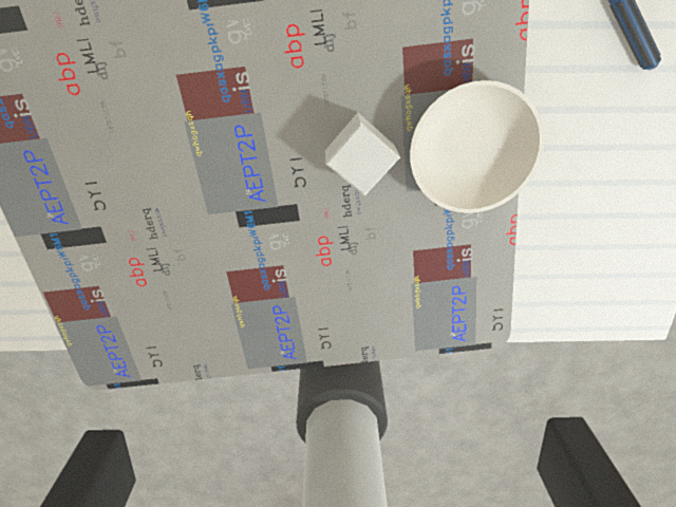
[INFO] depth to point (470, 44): 33.9 centimeters
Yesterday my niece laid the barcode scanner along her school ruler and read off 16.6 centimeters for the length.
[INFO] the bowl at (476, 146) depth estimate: 36.8 centimeters
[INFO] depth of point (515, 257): 41.7 centimeters
